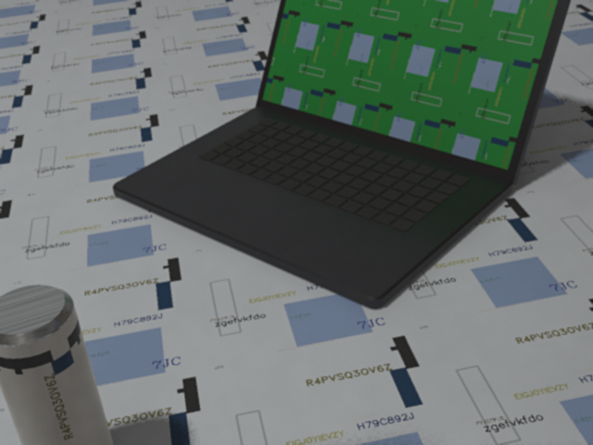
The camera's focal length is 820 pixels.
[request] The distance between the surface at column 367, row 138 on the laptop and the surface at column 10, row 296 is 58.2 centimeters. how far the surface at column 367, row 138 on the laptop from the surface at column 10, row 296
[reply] It's 58.2 centimeters, as stated.
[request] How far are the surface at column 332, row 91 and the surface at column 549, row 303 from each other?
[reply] It comes to 44.4 centimeters.
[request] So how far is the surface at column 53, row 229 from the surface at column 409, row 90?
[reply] It comes to 45.8 centimeters.
